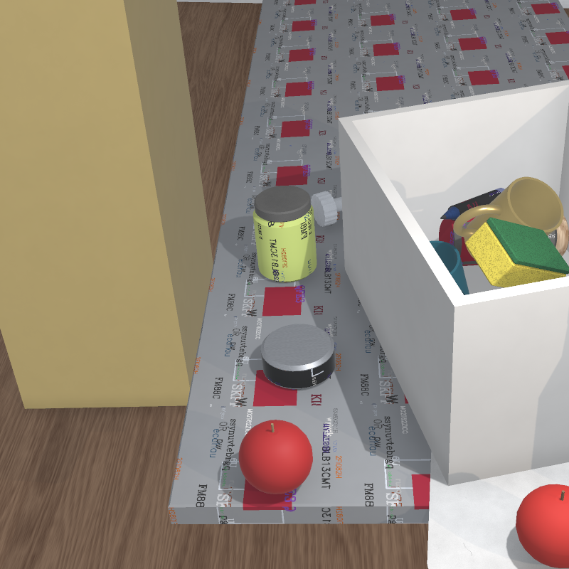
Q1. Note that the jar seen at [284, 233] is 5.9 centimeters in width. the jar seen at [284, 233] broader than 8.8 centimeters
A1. no

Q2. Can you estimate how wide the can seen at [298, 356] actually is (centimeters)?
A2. 6.4

